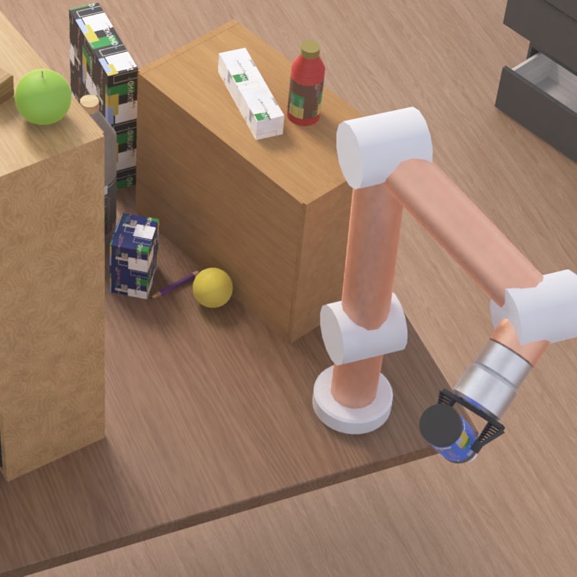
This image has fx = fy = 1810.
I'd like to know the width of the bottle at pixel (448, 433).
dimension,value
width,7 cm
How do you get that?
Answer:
Actual size ≈ 7.0 cm (given)
There's nothing to calculate: the width is 7.0 cm.
